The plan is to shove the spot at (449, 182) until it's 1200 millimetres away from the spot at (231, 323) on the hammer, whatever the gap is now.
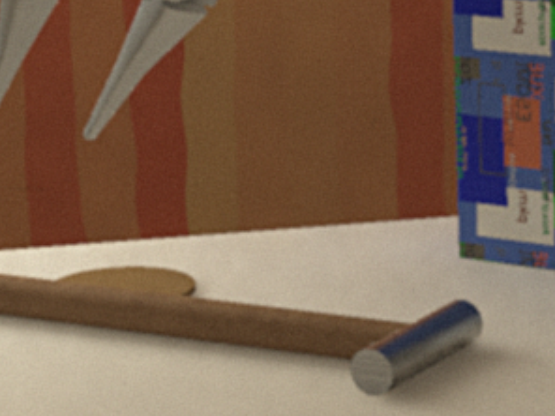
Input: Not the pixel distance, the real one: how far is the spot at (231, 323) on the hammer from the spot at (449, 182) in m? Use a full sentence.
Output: The Euclidean distance from the spot at (231, 323) on the hammer to the spot at (449, 182) measures 0.63 m.
